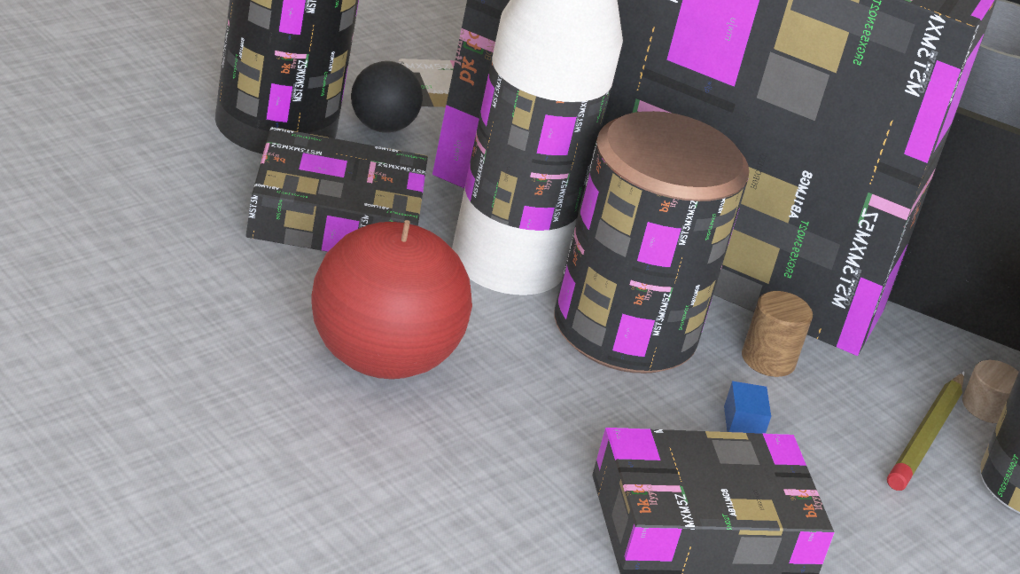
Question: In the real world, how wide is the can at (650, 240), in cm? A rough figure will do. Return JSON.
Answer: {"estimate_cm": 7}

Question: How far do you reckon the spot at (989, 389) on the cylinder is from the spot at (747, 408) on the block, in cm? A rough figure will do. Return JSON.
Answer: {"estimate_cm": 13}

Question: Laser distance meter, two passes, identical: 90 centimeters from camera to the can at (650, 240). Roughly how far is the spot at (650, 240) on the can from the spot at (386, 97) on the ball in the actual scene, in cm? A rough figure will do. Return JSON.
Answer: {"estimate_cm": 22}

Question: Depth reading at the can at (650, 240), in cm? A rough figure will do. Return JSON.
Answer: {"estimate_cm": 90}

